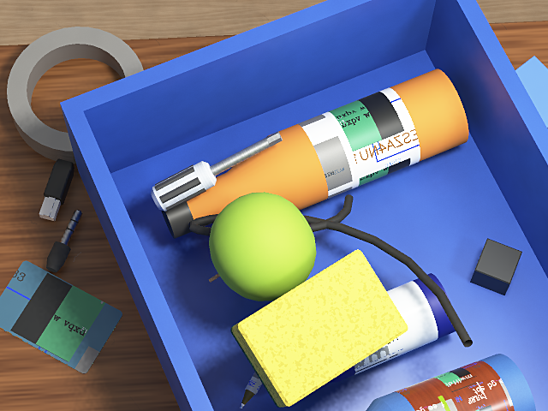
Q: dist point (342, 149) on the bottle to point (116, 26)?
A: approximately 1.158 metres
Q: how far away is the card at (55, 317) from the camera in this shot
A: approximately 1.119 metres
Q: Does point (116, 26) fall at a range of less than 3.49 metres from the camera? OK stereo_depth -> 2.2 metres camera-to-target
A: yep
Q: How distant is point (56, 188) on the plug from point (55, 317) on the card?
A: approximately 0.097 metres
